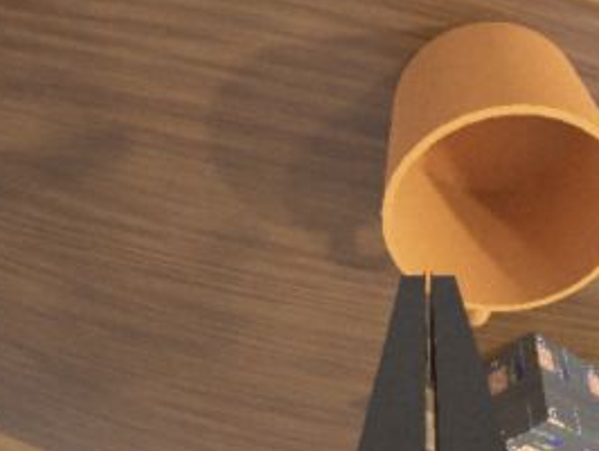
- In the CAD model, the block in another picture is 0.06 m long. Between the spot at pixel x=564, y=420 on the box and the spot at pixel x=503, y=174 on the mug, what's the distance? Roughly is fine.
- 0.15 m
